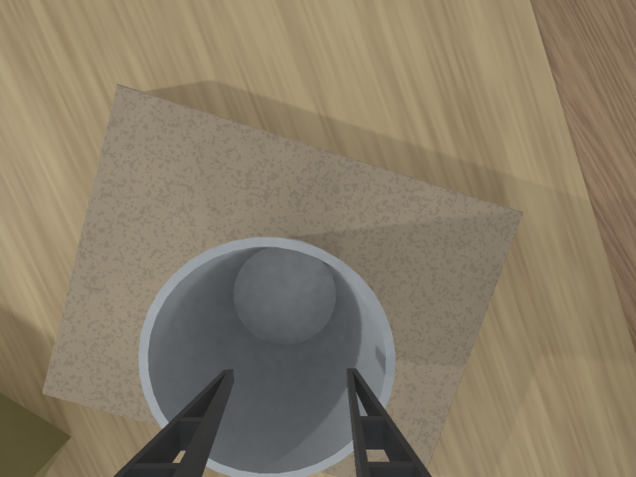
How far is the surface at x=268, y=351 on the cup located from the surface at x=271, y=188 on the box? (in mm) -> 80
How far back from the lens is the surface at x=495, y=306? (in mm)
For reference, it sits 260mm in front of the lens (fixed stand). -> 260
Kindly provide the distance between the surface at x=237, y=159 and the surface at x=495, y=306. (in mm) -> 165
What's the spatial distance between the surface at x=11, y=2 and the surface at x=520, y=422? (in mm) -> 365
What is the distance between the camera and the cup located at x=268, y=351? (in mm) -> 224
